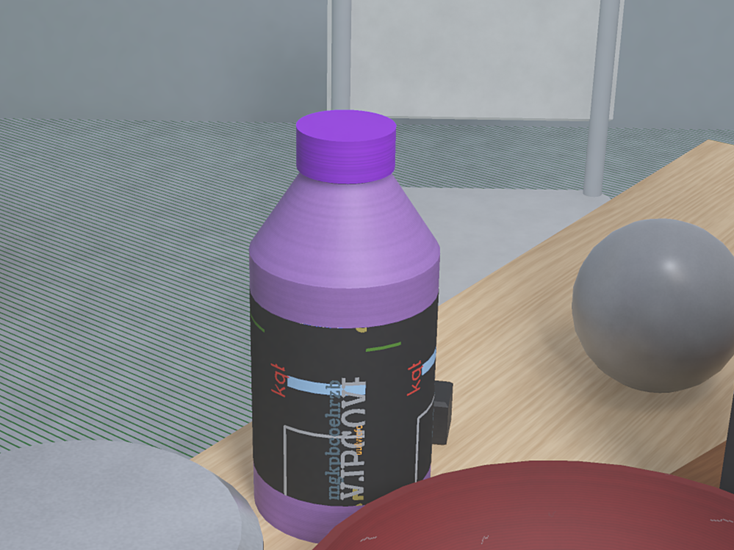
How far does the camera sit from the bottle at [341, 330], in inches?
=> 15.9 inches
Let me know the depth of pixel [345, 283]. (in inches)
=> 15.7 inches
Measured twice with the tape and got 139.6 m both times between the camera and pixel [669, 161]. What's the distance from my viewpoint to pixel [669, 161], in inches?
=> It looks closer to 139.6 inches, so I'd double-check that 139.6 m.
